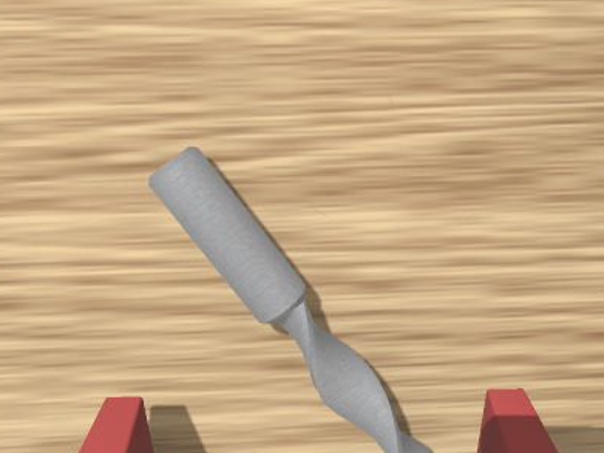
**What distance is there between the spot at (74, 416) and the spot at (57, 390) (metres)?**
0.007m

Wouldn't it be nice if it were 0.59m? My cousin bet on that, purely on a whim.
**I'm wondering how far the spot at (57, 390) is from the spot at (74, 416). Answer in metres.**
0.007m

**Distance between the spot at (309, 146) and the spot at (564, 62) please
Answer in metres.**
0.056m

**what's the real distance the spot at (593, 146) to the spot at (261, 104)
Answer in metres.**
0.071m

